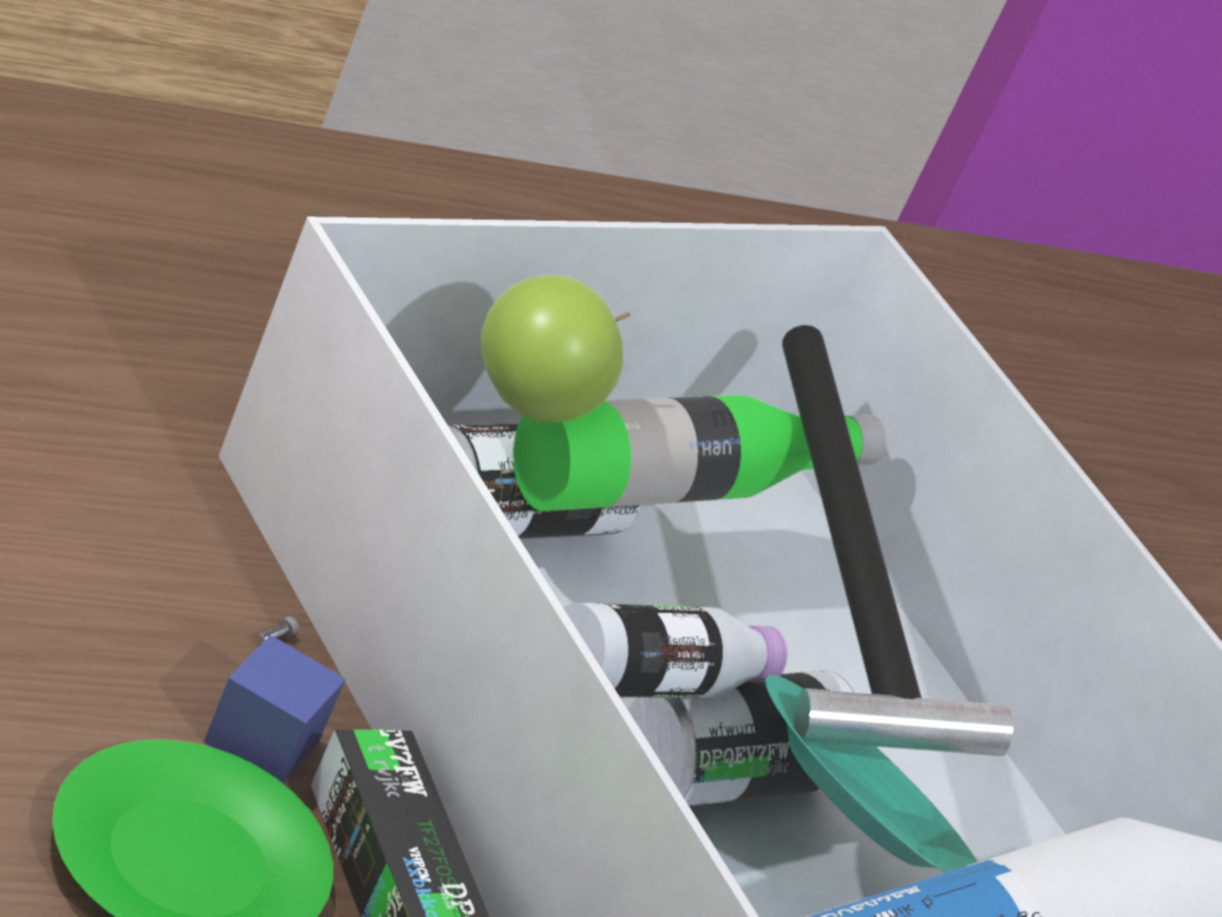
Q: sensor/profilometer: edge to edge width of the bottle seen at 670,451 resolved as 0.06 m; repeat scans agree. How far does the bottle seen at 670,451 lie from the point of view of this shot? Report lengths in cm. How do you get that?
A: Physical size = 6.0 cm (as stated)
Edge pixels: (659, 399), (665, 502)
Size in the image = sqrt((665 - 659)^2 + (502 - 399)^2) = 103 px
Focal length: about 3220 px
Distance = focal length * physical size / size in the image = 3220 * 6.0 / 103 = 187.6 cm
